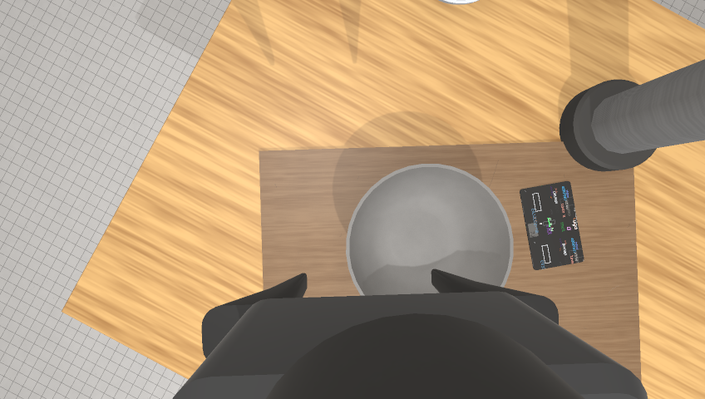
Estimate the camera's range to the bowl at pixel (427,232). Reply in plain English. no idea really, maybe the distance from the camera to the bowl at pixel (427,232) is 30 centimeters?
30.6 centimeters, roughly.
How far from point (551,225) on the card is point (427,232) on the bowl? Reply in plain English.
~13 centimeters
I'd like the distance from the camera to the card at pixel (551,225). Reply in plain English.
It's 31 centimeters away.
